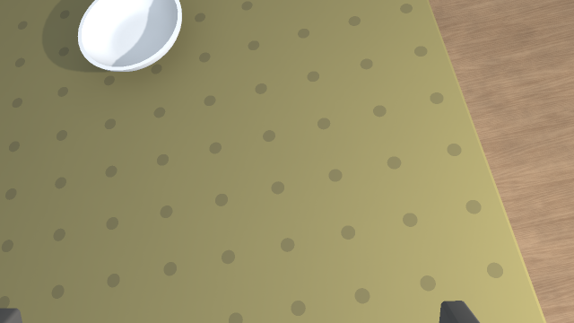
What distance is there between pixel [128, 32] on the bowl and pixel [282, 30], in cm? 12.1 centimeters
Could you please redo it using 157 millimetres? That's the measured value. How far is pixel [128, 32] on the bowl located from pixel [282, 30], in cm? 15.7 centimeters
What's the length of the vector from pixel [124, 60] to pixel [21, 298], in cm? 23.3 centimeters
